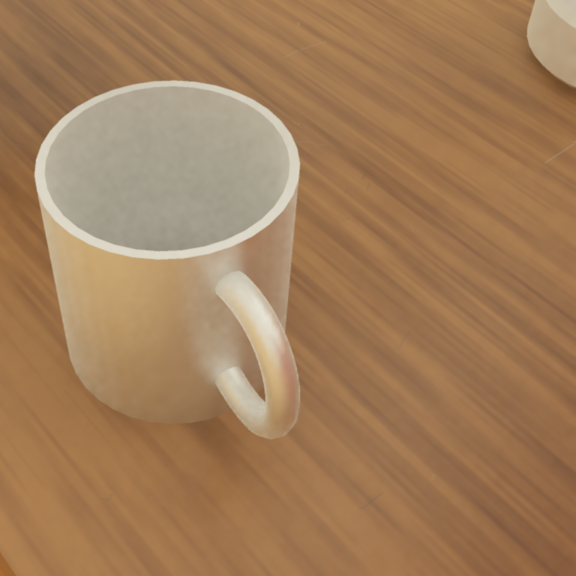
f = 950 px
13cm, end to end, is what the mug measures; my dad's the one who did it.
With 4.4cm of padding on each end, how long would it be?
21.8cm
